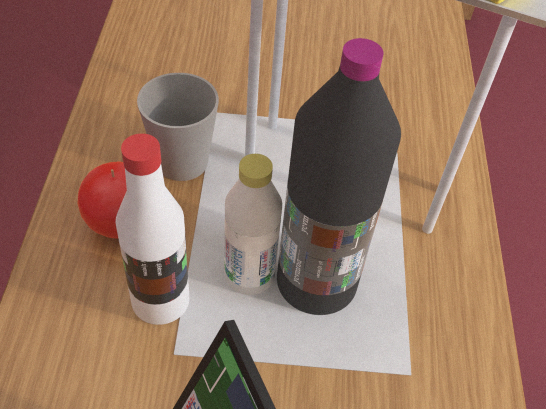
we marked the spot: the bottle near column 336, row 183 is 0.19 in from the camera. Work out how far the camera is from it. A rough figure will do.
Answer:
0.19 in can't be right. It looks like about 22 in.
